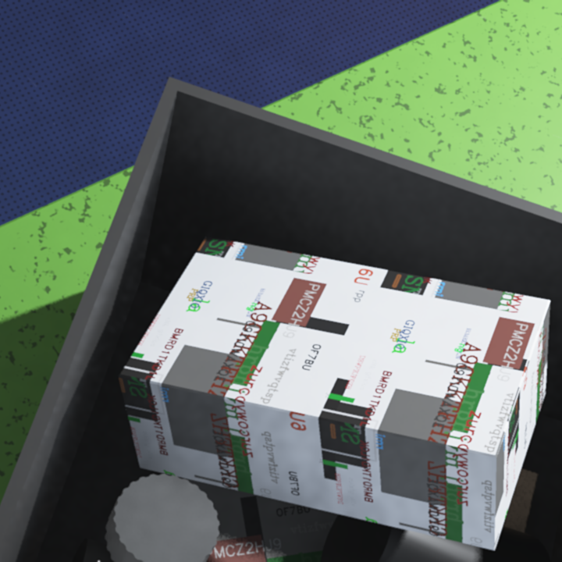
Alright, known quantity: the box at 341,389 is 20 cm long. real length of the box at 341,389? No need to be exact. 20 cm
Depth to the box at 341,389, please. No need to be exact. Roughly 67 cm
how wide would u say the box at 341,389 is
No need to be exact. Roughly 12 cm
